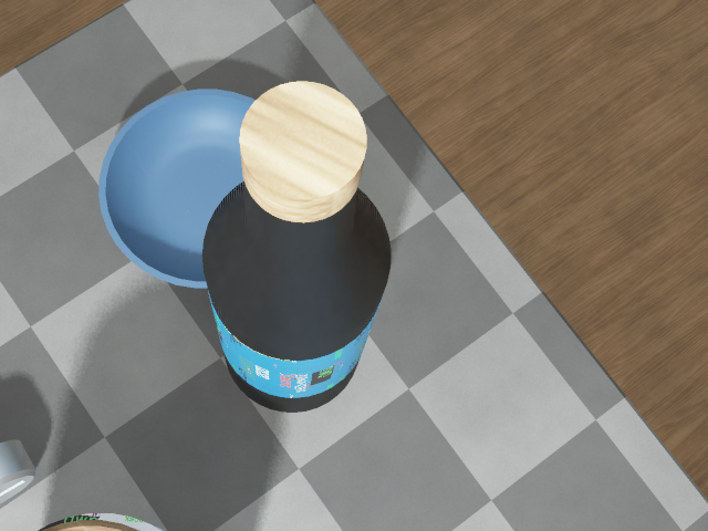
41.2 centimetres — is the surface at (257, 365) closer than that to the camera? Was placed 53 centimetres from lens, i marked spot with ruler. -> no
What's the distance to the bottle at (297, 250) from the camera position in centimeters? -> ~40.2 centimetres
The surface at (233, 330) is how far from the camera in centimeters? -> ~48.5 centimetres
